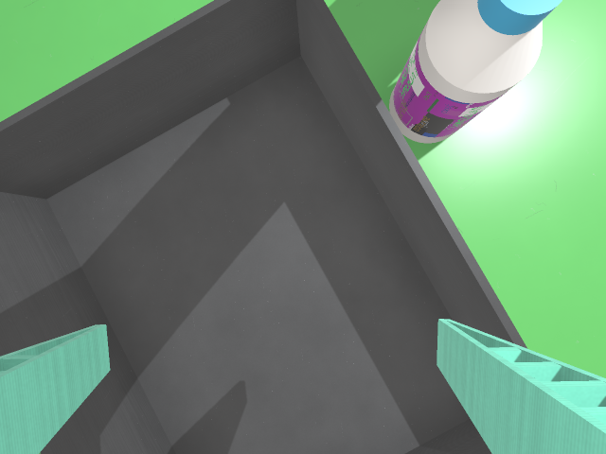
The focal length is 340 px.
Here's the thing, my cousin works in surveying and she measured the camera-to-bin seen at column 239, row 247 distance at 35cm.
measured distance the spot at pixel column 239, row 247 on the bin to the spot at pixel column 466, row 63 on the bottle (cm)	25.2
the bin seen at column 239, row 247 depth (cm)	35
